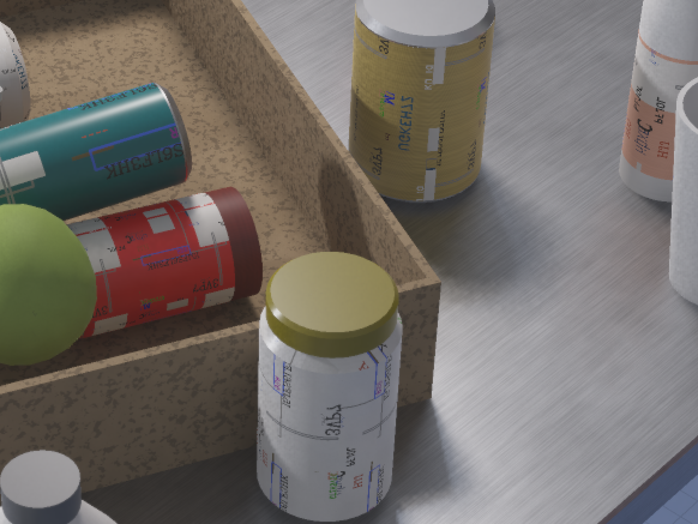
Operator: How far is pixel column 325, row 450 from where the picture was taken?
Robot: 98.3 centimeters
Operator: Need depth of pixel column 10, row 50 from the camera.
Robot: 119.4 centimeters
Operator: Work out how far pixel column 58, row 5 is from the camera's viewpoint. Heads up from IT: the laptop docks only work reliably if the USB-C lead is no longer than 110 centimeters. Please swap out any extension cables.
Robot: 133.8 centimeters
